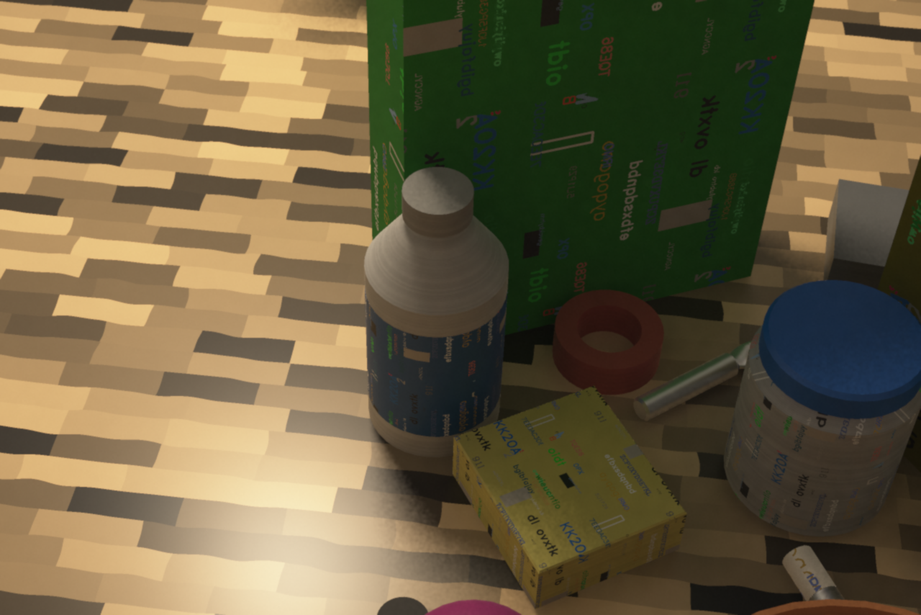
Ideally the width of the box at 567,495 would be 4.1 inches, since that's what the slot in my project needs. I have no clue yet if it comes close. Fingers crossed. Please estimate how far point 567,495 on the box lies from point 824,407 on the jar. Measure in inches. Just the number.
4.6
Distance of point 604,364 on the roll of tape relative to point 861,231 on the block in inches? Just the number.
6.4
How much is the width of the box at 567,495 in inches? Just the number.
3
